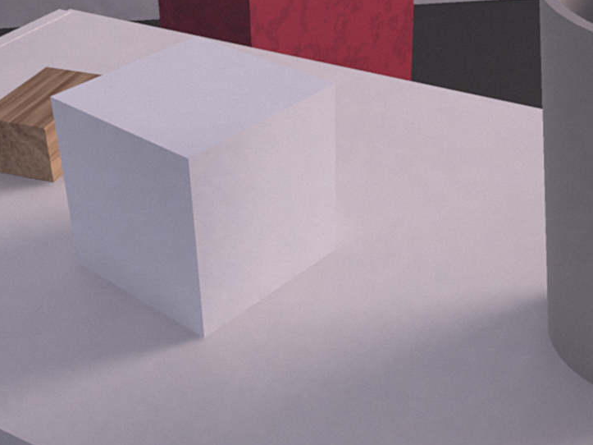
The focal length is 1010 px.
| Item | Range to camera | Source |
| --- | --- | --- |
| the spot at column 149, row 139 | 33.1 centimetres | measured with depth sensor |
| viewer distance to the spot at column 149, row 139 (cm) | 33.1 |
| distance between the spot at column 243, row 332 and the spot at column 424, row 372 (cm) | 6.6 |
